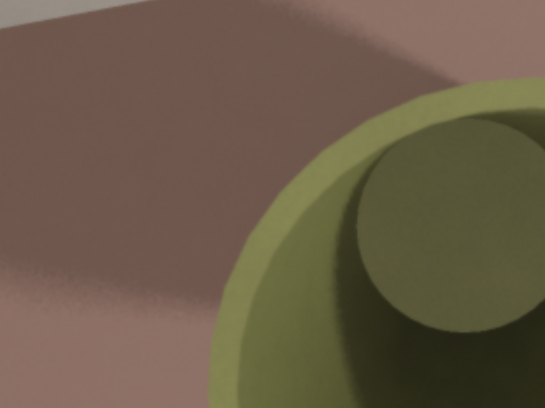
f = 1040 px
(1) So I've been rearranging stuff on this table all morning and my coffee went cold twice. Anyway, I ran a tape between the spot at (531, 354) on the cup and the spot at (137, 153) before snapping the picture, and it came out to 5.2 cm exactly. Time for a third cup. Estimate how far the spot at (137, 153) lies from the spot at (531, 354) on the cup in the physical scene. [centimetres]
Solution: 5.2 cm.
